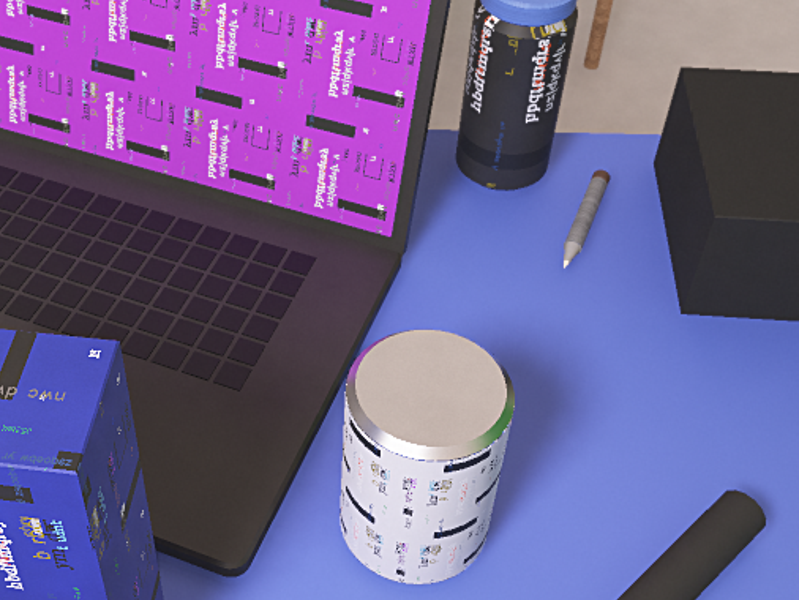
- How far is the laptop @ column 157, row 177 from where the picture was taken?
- 75 centimeters
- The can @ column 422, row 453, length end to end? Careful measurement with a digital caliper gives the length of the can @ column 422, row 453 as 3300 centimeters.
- 3300 centimeters can't be right. It looks like about 12.4 centimeters.
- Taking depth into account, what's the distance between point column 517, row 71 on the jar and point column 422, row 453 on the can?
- 29.4 centimeters
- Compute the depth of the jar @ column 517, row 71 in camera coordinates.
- 68.9 centimeters
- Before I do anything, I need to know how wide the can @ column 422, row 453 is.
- 7 centimeters
